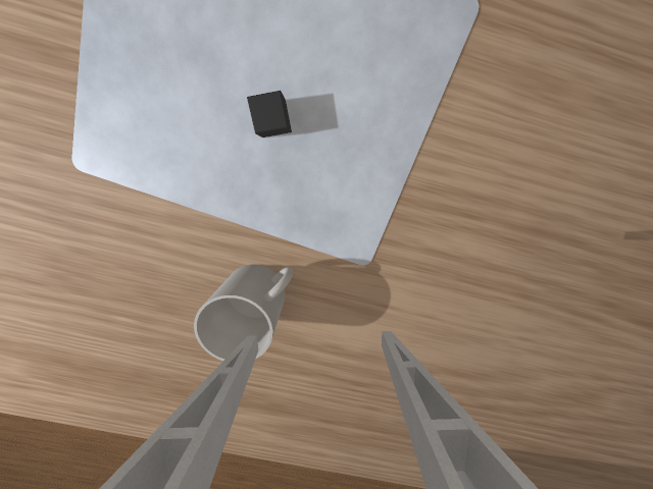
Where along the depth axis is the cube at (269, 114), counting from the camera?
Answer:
About 0.262 meters from the camera.
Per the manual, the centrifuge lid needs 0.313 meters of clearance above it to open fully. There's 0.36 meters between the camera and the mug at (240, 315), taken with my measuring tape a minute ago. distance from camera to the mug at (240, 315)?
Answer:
It's 0.36 meters.
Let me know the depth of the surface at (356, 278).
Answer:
The depth is 0.354 meters.
